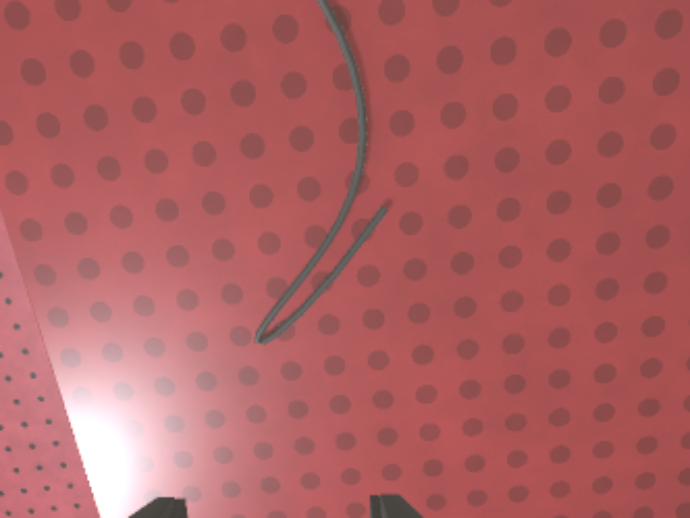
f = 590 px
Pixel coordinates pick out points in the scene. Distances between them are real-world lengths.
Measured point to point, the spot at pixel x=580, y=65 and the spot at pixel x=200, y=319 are 27.1 cm apart.
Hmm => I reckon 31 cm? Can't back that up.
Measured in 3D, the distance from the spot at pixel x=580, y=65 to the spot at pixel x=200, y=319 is 27.1 cm.
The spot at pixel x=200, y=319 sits 37.9 cm from the camera.
